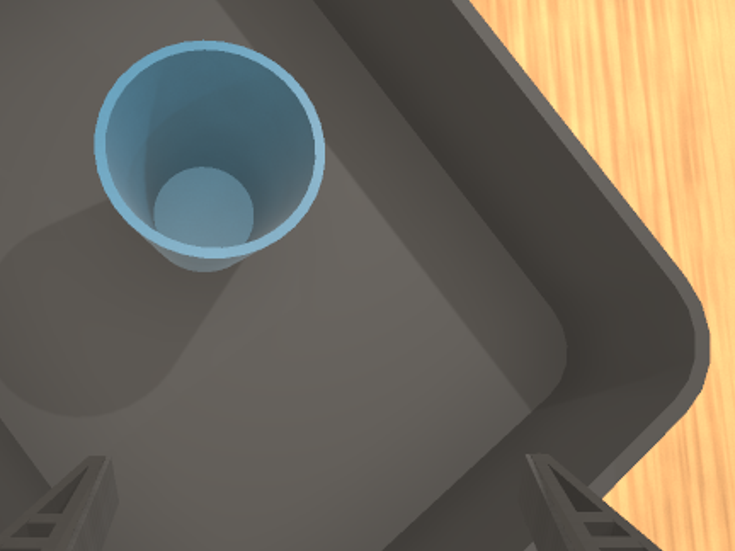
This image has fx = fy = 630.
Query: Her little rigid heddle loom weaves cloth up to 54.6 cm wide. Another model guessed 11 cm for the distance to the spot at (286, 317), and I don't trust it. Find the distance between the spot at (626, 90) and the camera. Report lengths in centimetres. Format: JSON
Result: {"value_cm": 33}
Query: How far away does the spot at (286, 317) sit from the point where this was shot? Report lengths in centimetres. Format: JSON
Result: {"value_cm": 26}
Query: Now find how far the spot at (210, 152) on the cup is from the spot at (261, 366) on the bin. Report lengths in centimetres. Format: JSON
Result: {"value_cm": 8.8}
